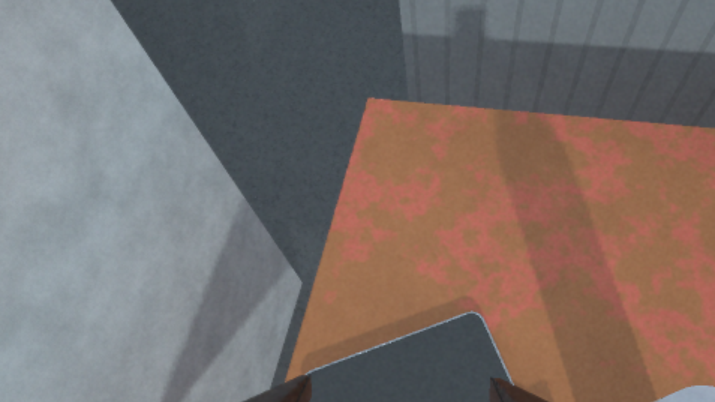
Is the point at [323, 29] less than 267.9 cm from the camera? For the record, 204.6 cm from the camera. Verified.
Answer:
yes
